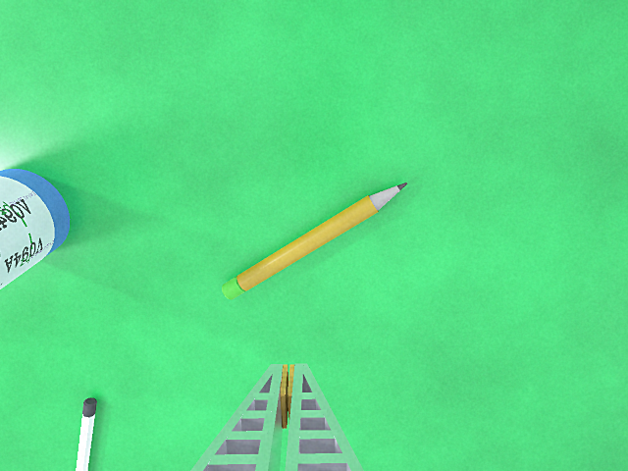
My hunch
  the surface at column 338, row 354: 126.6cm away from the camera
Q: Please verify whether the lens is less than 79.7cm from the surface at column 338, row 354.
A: Yes.
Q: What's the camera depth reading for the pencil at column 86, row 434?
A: 29.5cm.
